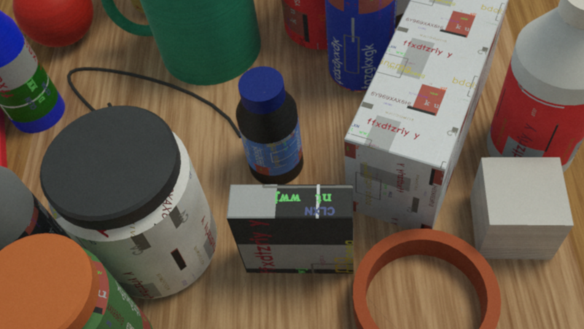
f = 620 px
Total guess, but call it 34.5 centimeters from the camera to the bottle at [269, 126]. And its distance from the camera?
41.6 centimeters

